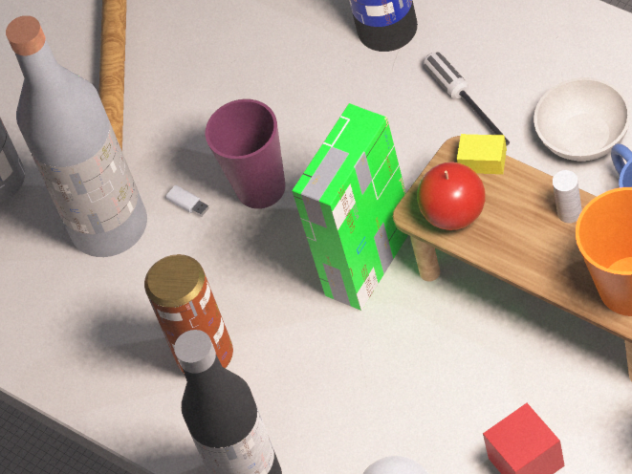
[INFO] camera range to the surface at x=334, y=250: 2.07 m
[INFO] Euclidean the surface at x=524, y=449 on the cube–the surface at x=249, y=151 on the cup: 0.43 m
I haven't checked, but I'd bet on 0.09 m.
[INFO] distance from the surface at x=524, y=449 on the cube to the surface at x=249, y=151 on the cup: 0.43 m
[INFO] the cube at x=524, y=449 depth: 1.99 m
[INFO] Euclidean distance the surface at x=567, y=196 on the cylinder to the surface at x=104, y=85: 0.52 m
